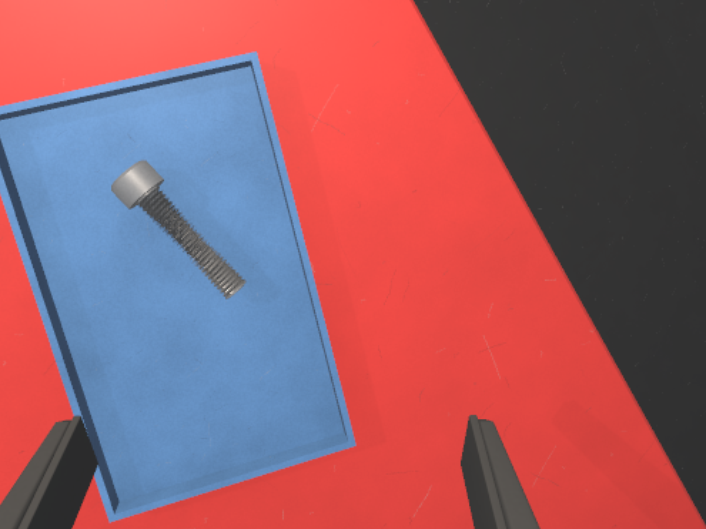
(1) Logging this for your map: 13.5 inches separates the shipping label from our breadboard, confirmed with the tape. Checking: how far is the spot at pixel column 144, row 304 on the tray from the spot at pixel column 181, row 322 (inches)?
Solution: 0.6 inches
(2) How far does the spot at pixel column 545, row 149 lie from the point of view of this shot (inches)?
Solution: 46.1 inches
